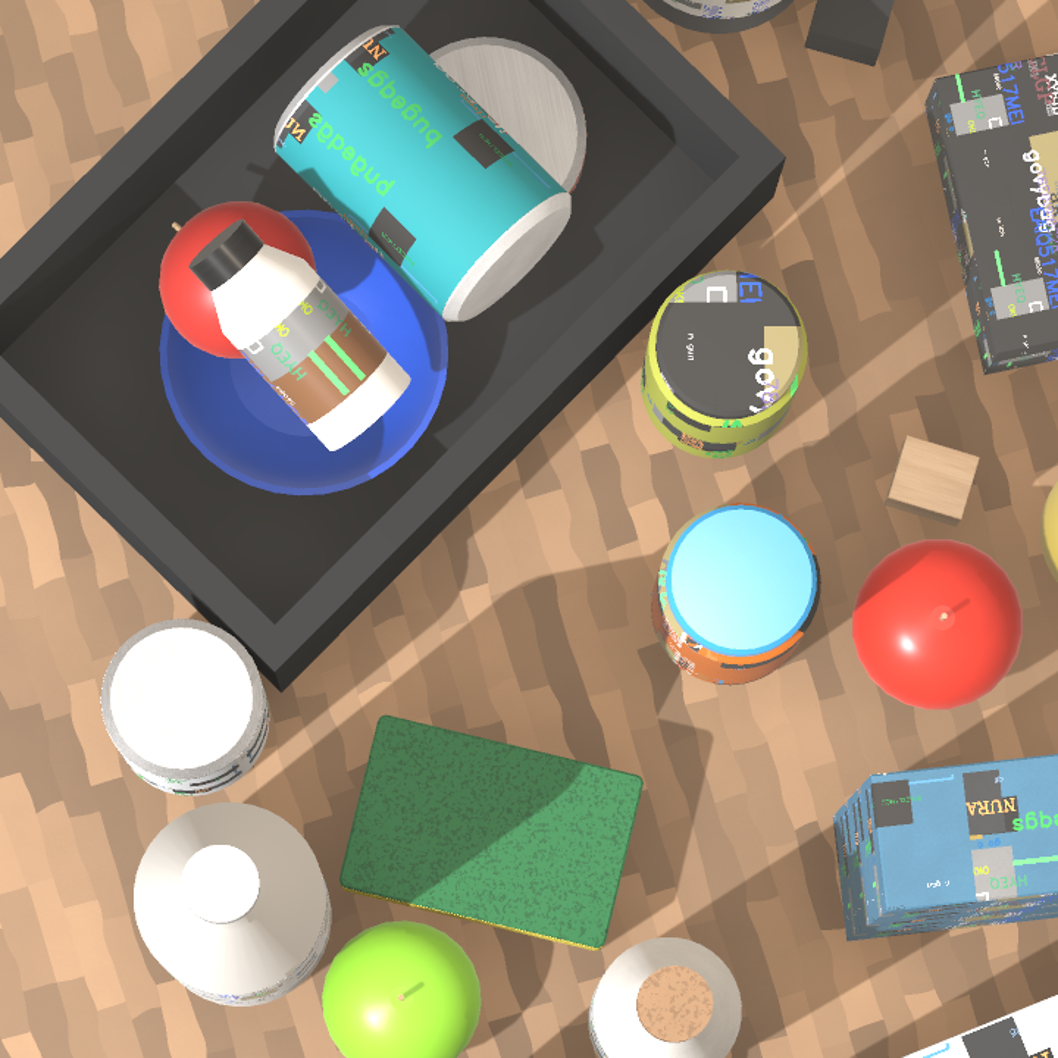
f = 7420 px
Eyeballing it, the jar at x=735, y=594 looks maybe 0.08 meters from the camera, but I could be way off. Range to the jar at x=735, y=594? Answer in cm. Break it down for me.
Real size: about 6.5 cm
Opposite edges: (663, 558), (805, 629)
Apparent size = sqrt((805 - 663)^2 + (629 - 558)^2) = 159 px
Depth = focal length * real size / apparent size = 7420 * 6.5 / 159 = 303.3 cm
